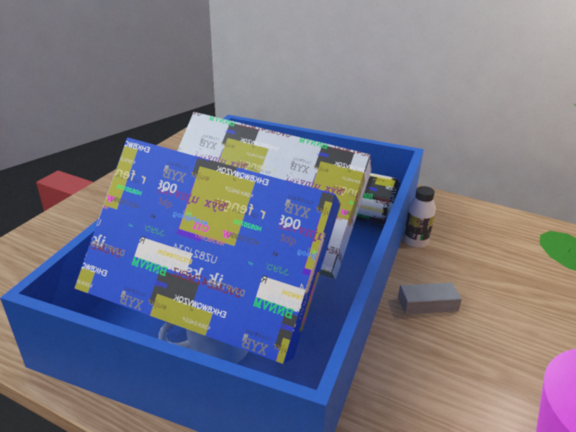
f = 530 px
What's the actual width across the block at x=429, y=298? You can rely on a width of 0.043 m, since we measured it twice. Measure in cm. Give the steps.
Real size ≈ 4.3 cm, as given
So the width is 4.3 cm.
